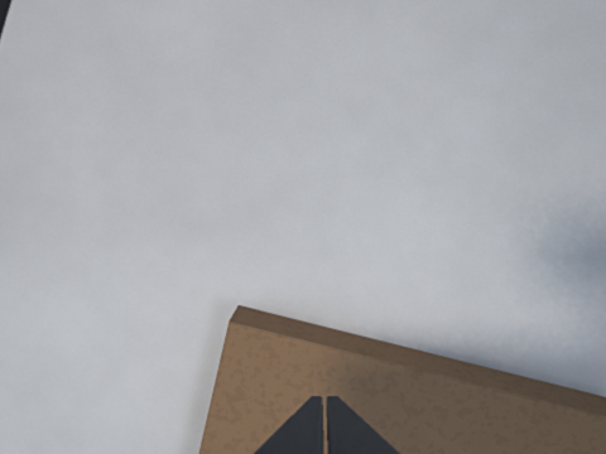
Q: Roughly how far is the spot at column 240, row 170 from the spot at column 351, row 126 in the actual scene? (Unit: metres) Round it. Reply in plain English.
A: 0.05m
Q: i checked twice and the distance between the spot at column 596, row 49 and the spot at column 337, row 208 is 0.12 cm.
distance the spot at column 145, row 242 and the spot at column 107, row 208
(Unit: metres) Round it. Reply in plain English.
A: Roughly 0.02m in a straight line.
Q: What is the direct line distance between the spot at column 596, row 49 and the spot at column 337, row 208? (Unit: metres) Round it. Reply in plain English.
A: Roughly 0.12m. The 0.12 cm figure must have the wrong number or unit.
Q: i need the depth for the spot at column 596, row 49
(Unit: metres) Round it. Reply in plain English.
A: I'd say 0.23m.
